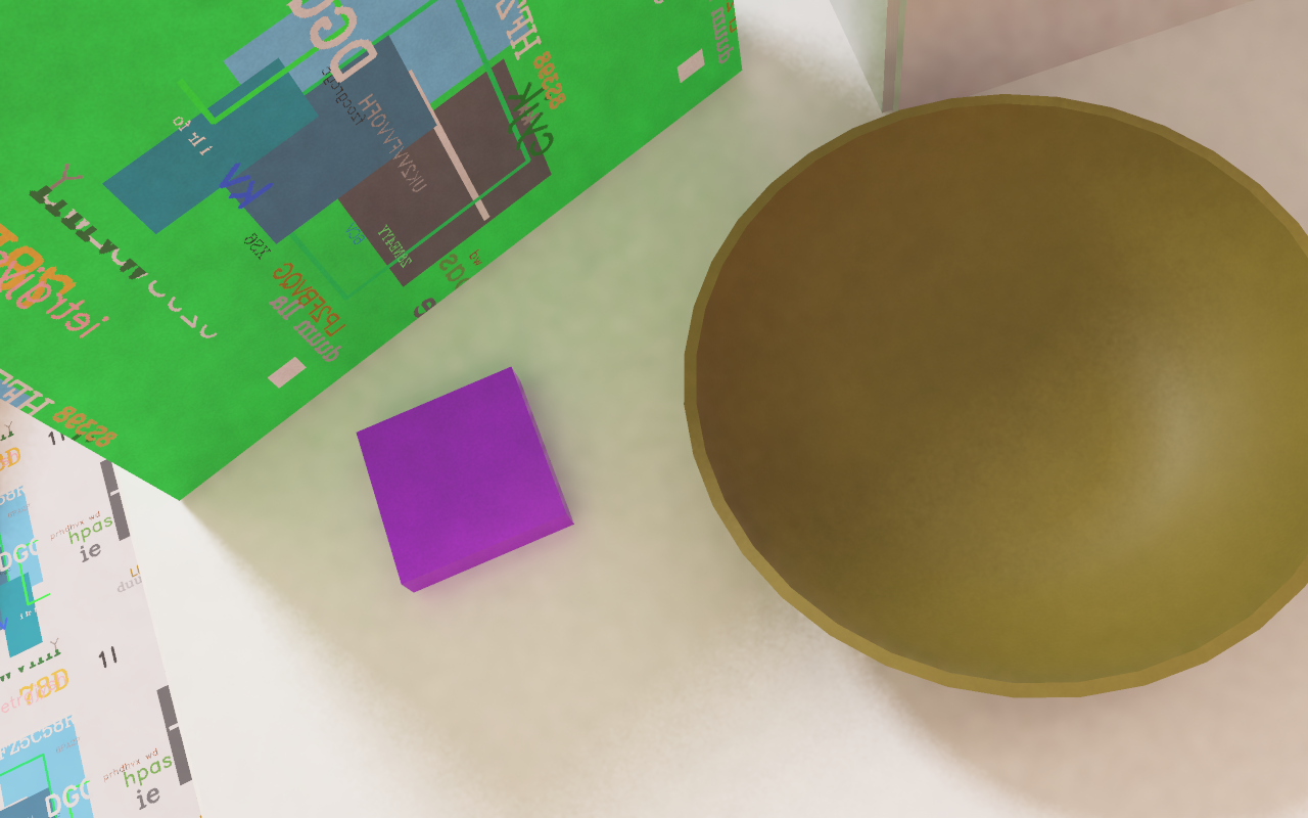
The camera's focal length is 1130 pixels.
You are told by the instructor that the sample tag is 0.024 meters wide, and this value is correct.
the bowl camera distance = 0.298 meters
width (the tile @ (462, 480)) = 0.048 meters
